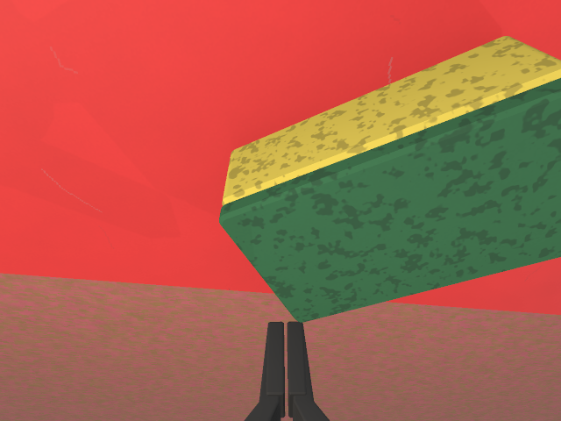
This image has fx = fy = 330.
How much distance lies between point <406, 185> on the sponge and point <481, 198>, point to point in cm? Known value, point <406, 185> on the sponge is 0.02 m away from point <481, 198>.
Straight line: 2 cm.
